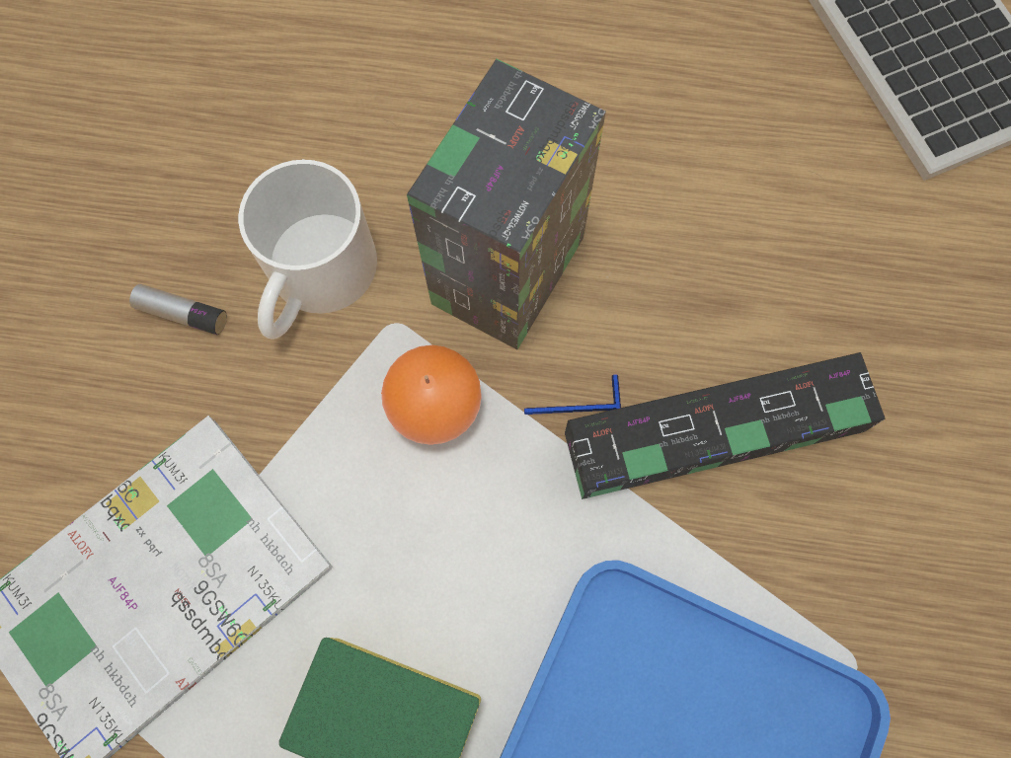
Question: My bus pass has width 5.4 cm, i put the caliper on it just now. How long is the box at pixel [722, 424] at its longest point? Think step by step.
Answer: Distance from the camera ~ 58.7 cm
Endpoints: (572, 460), (874, 388)
Apparent span = sqrt((874 - 572)**2 + (460 - 388)**2) = 310 px
Focal length ~ 910 px
Physical span = distance from the camera * apparent span / focal length = 58.7 * 310 / 910 = 20.0 cm
